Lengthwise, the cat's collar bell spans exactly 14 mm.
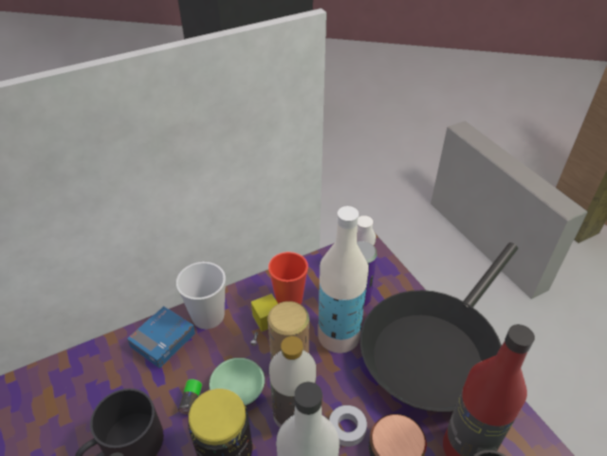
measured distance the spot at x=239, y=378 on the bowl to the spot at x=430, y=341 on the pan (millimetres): 344
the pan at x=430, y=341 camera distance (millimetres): 981
